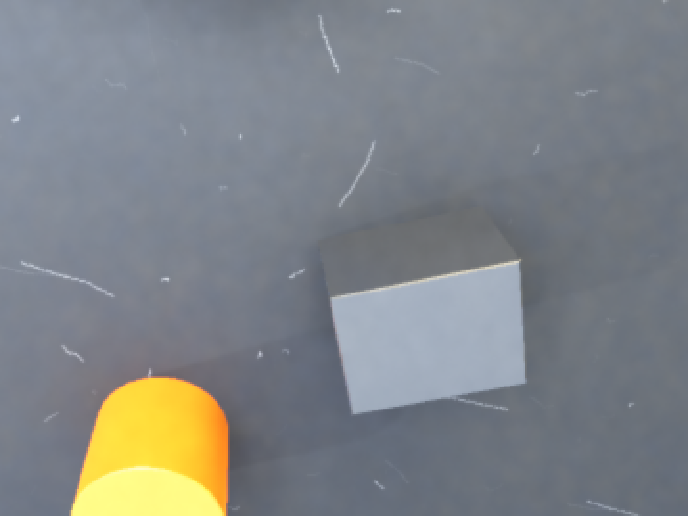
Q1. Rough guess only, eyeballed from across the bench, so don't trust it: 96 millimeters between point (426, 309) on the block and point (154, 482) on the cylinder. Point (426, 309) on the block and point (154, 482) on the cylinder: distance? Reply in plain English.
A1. I get 99 millimeters.

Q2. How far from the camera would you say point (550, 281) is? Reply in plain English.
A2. About 278 millimeters from the camera.

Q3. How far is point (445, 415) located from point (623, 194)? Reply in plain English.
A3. Roughly 99 millimeters in a straight line.

